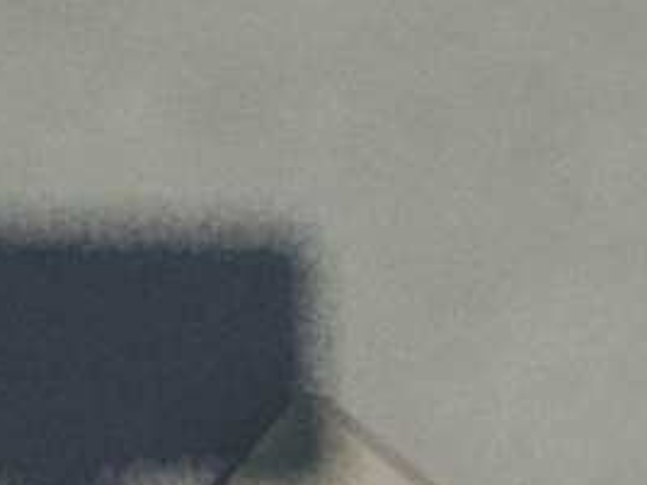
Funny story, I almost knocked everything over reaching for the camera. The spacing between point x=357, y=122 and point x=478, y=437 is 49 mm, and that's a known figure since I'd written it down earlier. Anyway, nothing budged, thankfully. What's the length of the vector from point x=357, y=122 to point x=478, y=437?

49 mm.

